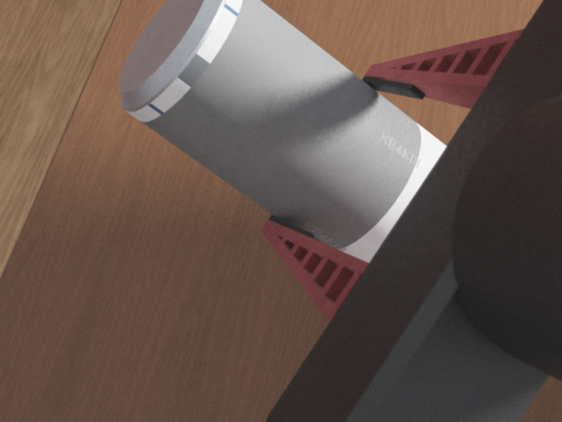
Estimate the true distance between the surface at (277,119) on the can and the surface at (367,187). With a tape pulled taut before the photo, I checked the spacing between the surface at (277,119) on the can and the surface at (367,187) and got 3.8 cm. It comes to 3.8 cm.
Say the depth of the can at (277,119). Depth: 44.2 cm.
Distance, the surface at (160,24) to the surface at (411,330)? 17.2 cm
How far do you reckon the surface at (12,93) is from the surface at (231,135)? Straight line: 176.5 cm.
